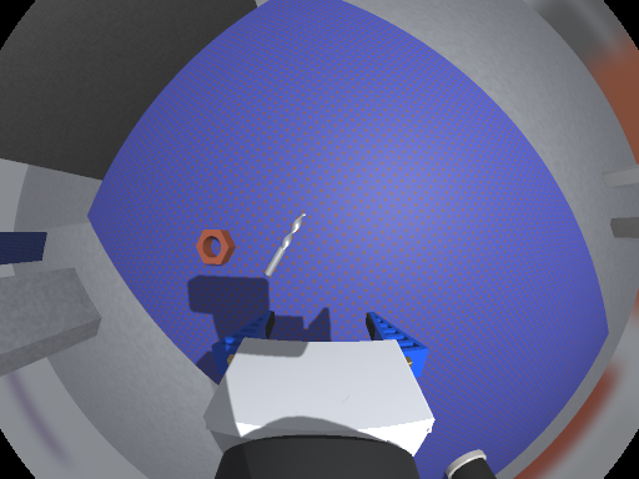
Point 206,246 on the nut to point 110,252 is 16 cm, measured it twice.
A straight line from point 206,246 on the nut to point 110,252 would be 16 cm long.
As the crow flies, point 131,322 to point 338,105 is 144.6 cm.
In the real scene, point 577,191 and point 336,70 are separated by 176.6 cm, point to point.
